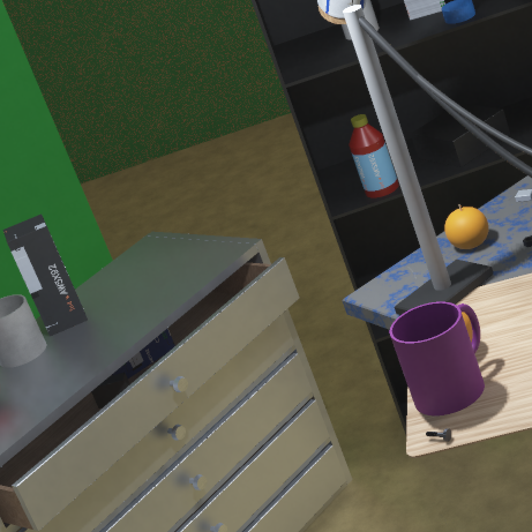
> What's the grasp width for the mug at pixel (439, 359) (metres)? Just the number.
0.09
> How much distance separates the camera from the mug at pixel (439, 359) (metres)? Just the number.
1.82
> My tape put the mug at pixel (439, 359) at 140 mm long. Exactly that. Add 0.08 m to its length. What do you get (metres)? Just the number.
0.22
